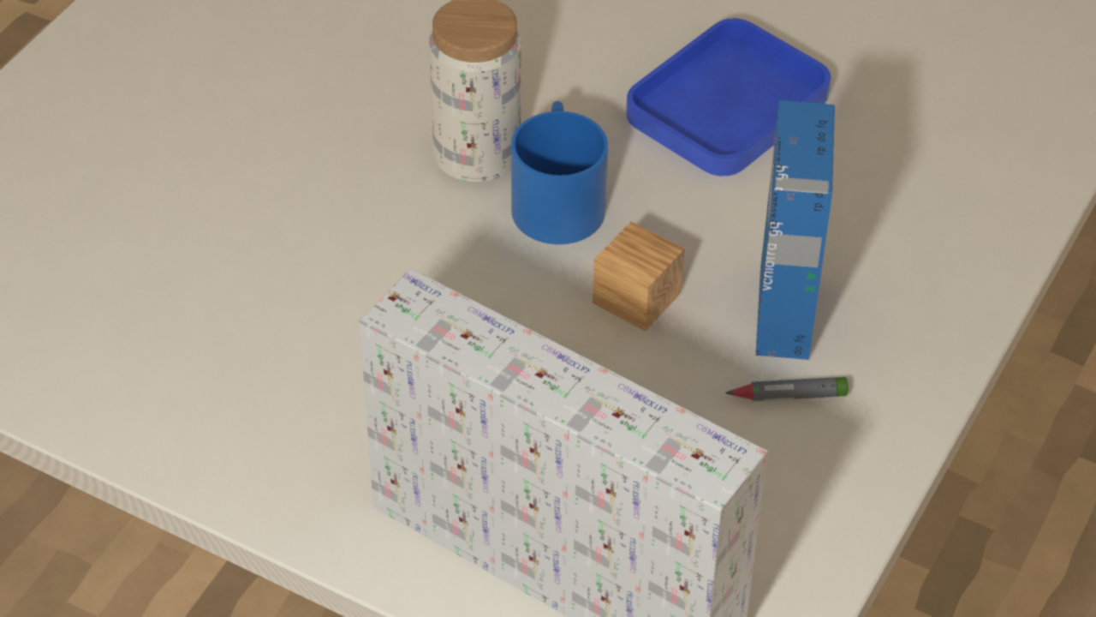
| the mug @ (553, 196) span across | 8cm |
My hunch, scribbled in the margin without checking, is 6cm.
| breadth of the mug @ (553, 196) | 8cm |
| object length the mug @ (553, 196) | 12cm |
